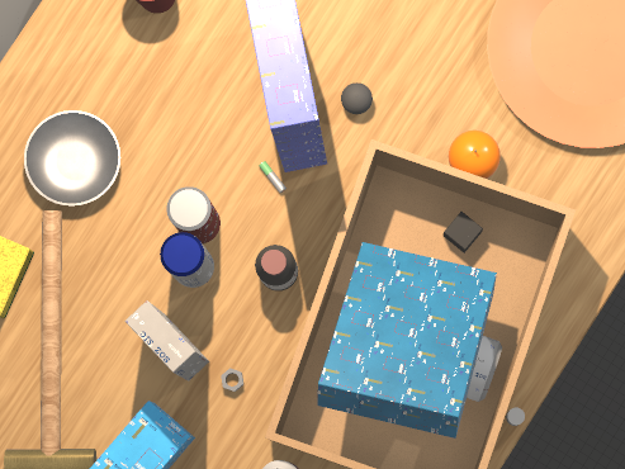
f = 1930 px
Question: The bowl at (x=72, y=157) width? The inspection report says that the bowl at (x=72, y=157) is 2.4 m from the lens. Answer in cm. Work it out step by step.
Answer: Distance from the camera = 240.0 cm (from the question)
Opposite edges: (24, 157), (119, 157)
Size in pixels = 119 - 24 = 95 px
Actual size = distance from the camera · size in pixels / focal length = 240.0 · 95 / 1930 = 11.8 cm
